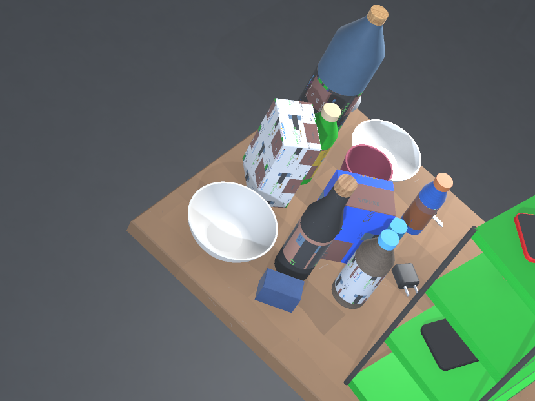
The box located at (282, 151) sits 180 cm from the camera.
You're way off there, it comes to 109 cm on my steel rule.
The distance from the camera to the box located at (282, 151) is 109 cm.
